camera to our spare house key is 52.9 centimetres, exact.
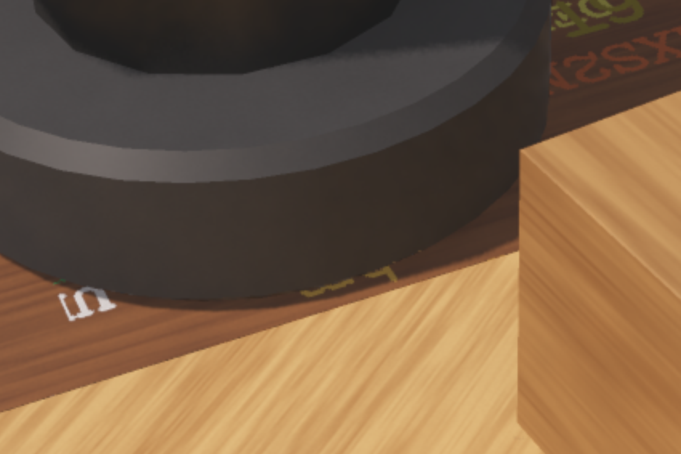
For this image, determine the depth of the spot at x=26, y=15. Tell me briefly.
The spot at x=26, y=15 is at a depth of 35.8 centimetres.
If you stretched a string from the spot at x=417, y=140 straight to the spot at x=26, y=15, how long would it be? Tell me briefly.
The spot at x=417, y=140 and the spot at x=26, y=15 are 8.6 centimetres apart.
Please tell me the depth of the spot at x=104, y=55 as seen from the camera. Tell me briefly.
Seen from the camera, the spot at x=104, y=55 lies at a depth of 34.3 centimetres.
